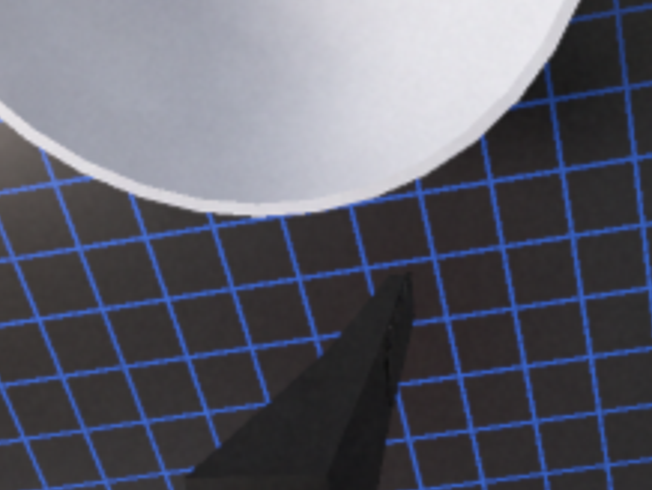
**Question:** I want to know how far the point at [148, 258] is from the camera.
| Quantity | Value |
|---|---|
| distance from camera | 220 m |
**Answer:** Roughly 222 mm. The 220 m figure must have the wrong number or unit.

